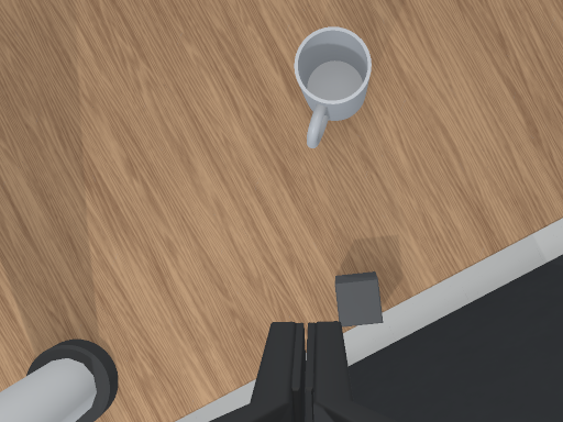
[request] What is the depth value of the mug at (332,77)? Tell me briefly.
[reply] 442mm, roughly.
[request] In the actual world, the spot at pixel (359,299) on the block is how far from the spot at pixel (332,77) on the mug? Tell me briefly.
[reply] Just about 227mm.
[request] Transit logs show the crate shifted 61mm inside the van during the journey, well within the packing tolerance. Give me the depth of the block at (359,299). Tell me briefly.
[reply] Approximately 412mm.
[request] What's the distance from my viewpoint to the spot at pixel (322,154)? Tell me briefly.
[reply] Estimated at 451mm.
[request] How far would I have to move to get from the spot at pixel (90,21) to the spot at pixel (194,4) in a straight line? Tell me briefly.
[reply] approx 112mm
